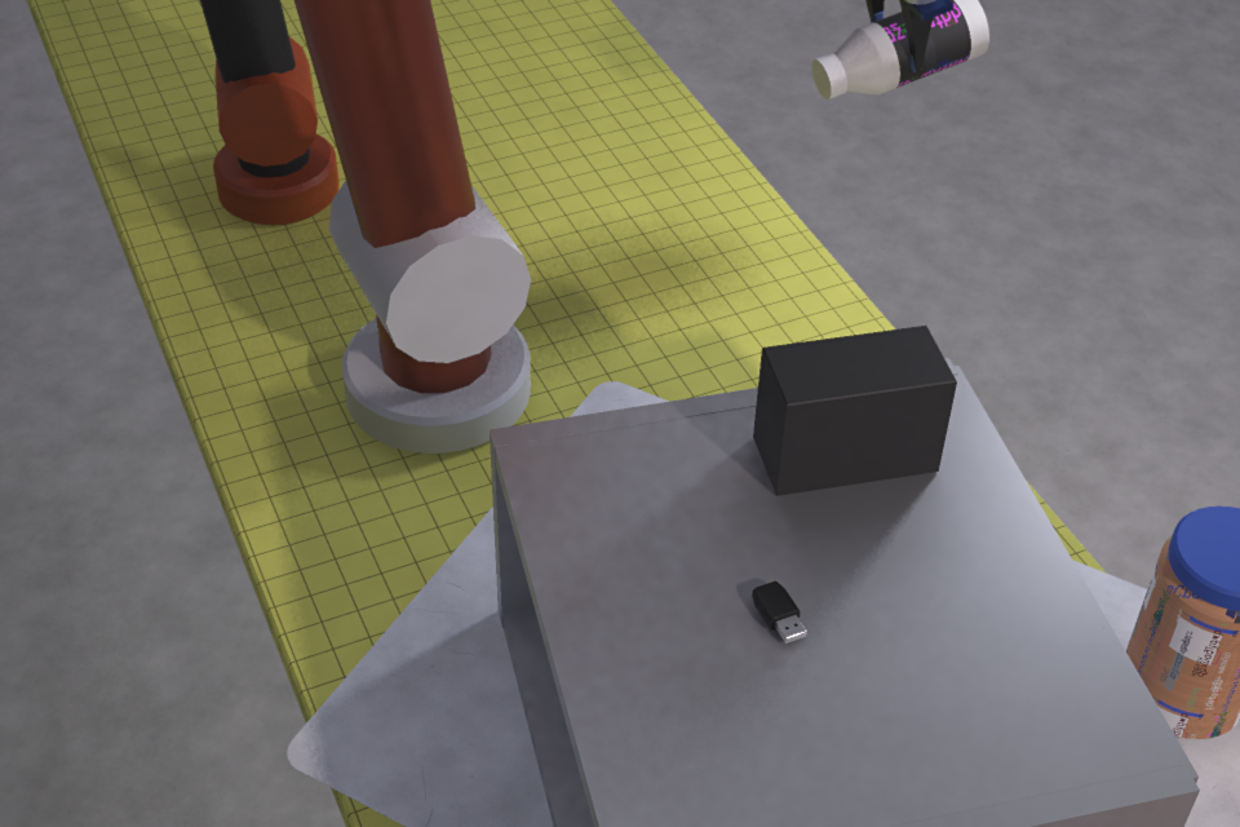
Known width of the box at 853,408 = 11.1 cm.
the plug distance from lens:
87.6 cm.
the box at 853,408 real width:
11.1 cm.
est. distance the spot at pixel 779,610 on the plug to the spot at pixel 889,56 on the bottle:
49.9 cm.
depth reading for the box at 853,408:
91.4 cm.
